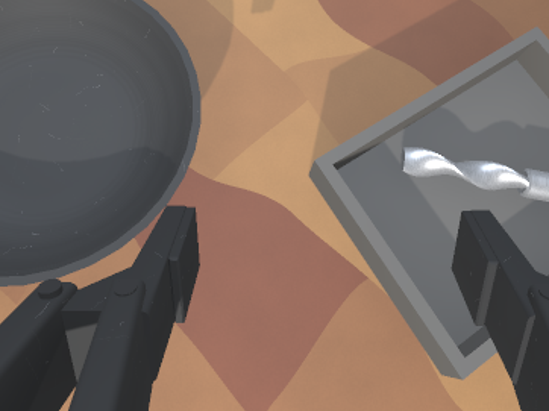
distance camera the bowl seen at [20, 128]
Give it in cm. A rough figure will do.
Roughly 20 cm.
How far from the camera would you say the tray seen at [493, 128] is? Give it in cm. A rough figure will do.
Roughly 21 cm.
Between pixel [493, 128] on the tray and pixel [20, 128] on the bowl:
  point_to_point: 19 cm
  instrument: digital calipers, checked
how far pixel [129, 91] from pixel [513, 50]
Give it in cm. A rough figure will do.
Roughly 16 cm.
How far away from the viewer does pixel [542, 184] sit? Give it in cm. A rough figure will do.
Roughly 20 cm.
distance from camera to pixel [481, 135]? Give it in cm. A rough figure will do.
Roughly 21 cm.
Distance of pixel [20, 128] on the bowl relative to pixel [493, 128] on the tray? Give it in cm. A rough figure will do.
19 cm.
